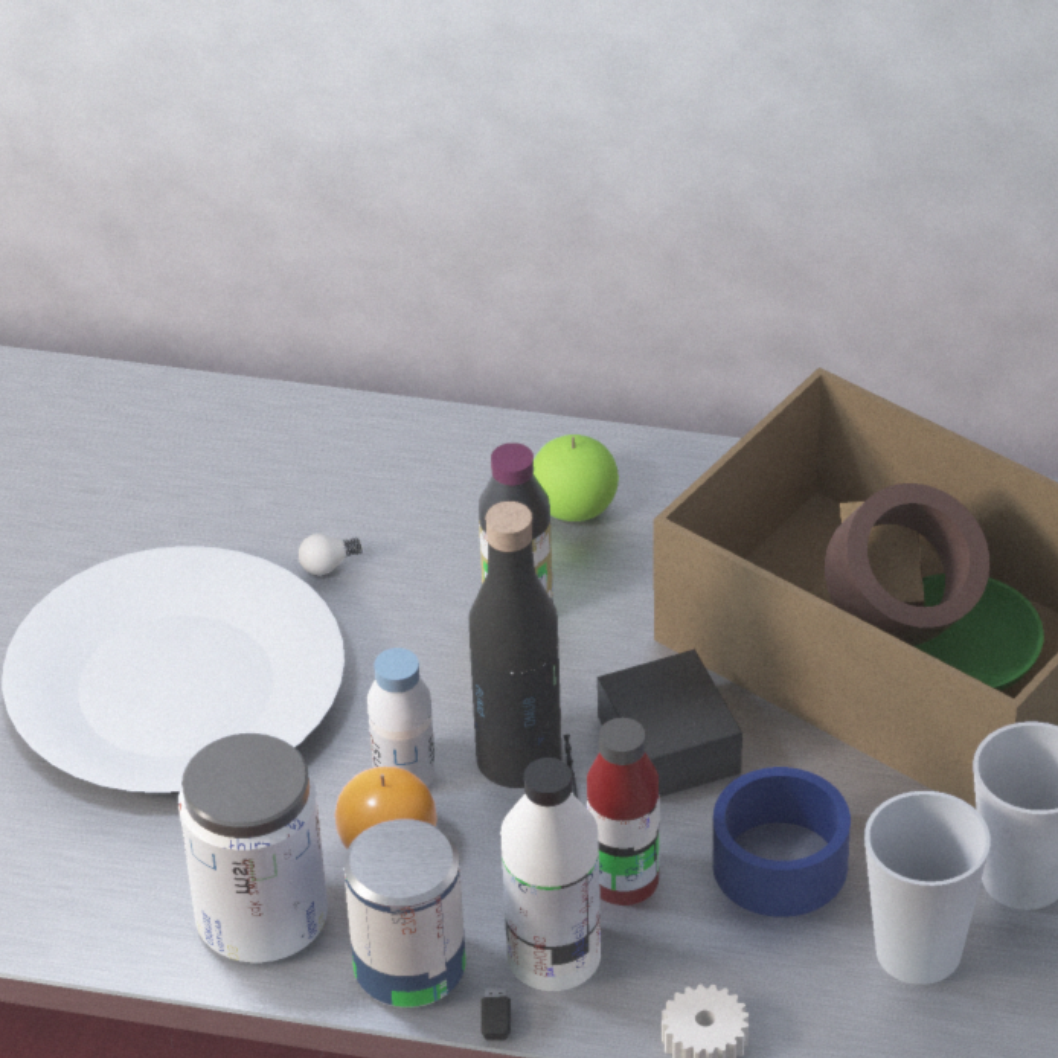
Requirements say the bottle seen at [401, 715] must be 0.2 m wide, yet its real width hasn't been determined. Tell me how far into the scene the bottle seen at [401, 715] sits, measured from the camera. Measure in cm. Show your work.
Actual size ≈ 4.2 cm
Edges: (369, 720), (431, 715)
Apparent size = √((431 - 369)² + (720 - 715)²) = 62 px
Focal length ≈ 3630 px
Depth = focal length · actual size / apparent size = 3630 · 4.2 / 62 = 245.9 cm
